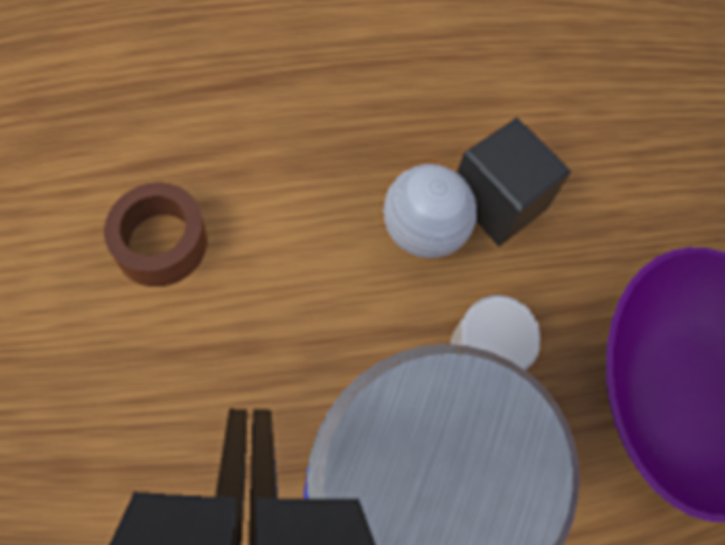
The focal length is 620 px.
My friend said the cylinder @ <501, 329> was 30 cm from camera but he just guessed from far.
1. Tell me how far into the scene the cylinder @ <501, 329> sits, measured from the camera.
Roughly 26.1 cm from the viewpoint.
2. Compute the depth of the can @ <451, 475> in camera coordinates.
15.1 cm or so.
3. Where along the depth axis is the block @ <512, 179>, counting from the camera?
The camera is 27.6 cm from the block @ <512, 179>.
